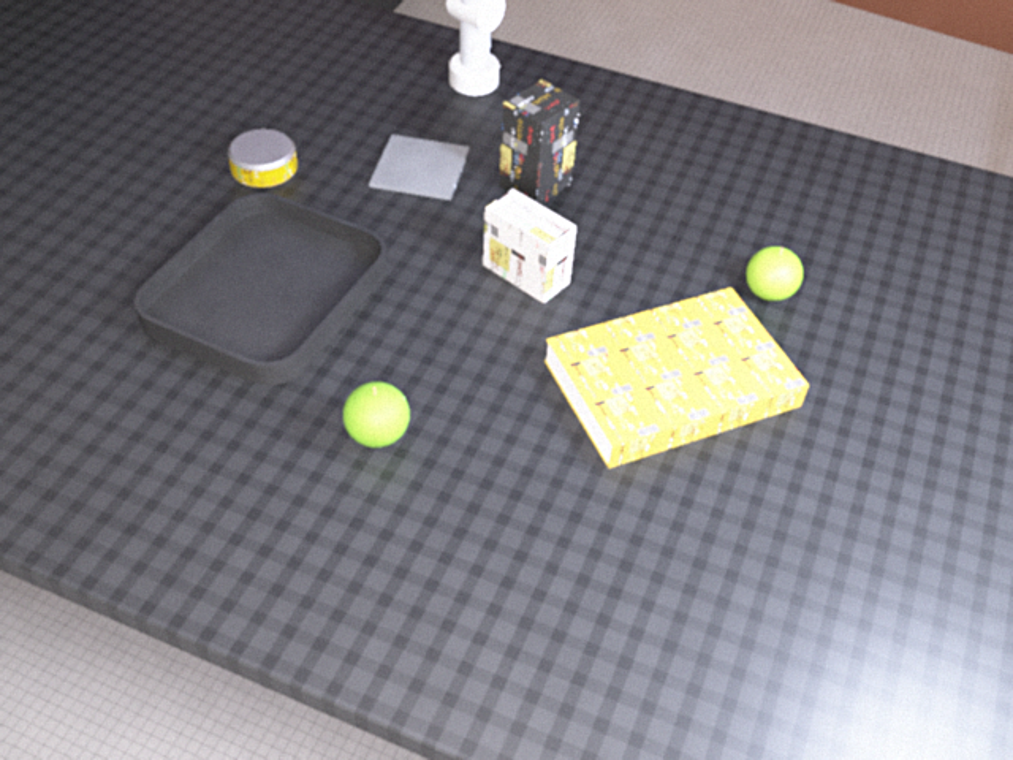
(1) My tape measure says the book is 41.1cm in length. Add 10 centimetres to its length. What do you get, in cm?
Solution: 51.1 centimetres
